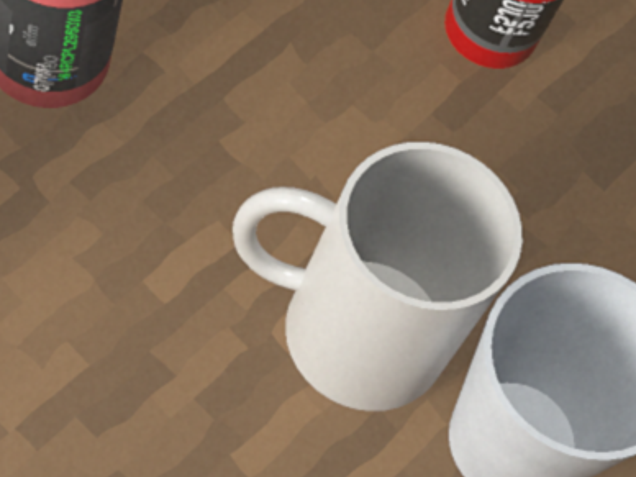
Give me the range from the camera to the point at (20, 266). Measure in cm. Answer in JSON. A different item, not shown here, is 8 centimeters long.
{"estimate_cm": 81.9}
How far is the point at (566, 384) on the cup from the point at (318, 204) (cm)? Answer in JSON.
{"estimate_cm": 15.3}
